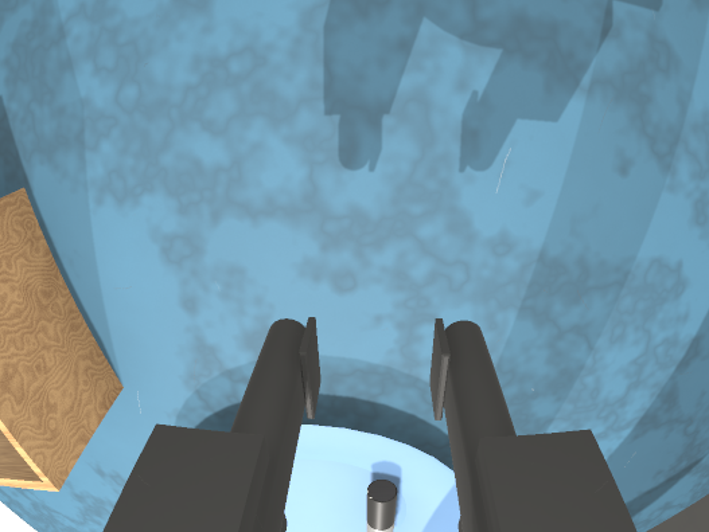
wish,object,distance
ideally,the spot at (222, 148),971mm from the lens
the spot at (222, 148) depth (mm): 172
